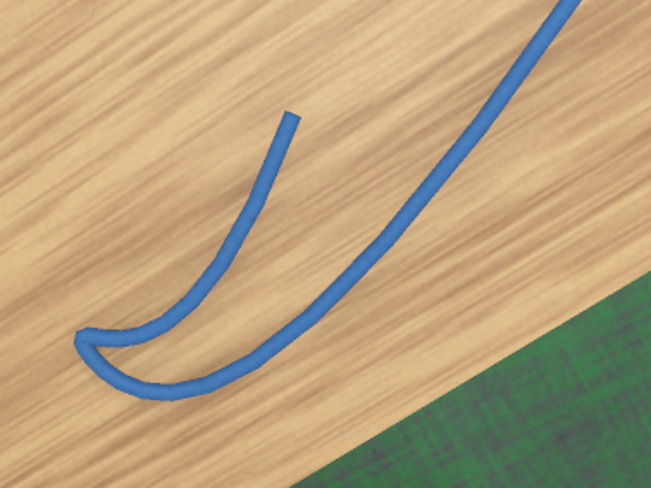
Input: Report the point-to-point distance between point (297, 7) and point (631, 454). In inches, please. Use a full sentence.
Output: The distance from point (297, 7) to point (631, 454) is 8.7 inches.
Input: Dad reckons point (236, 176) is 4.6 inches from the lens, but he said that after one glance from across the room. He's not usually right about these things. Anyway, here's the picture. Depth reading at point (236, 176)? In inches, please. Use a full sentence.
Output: The z-distance from the camera to point (236, 176) is 15.8 inches.
